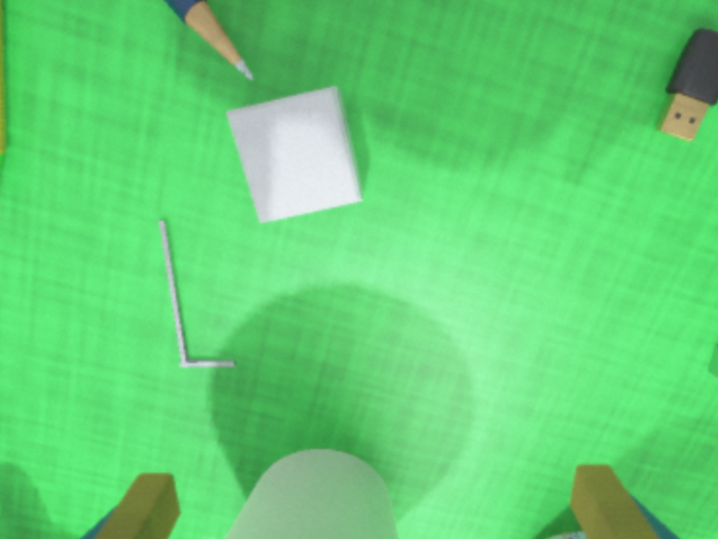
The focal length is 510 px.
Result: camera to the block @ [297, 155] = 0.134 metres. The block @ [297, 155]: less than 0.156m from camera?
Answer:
Yes
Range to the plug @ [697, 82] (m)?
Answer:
0.134
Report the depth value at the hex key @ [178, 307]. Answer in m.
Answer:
0.162
